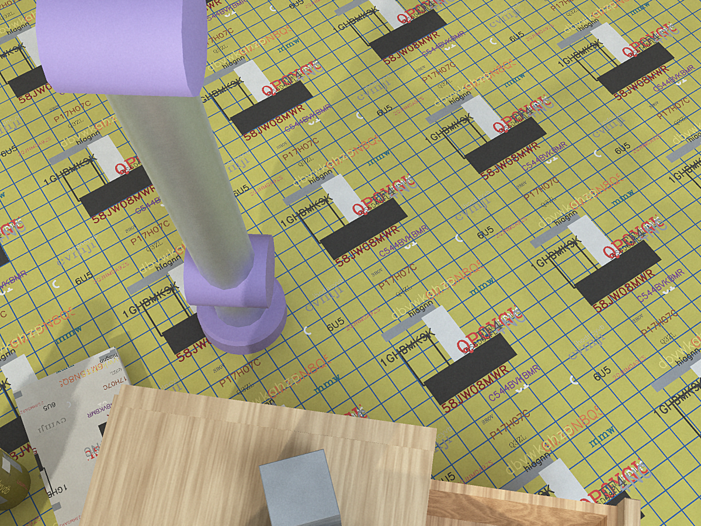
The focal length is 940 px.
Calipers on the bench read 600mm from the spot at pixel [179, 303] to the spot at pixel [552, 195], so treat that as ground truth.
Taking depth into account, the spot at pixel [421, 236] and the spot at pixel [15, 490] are 678mm apart.
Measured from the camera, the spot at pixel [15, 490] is 1229mm away.
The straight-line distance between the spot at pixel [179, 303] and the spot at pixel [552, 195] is 600mm.
